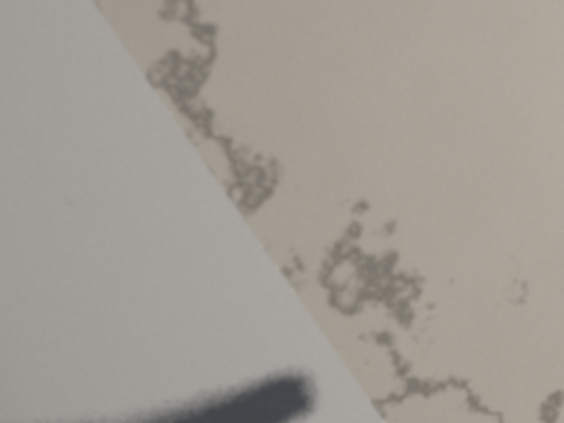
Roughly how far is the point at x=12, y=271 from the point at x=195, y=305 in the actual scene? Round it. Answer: Close to 4 cm.
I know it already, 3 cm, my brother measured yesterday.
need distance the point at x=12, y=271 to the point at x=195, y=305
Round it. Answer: Using the given value, 3 cm.
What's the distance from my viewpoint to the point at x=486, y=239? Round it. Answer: 11 cm from the camera.
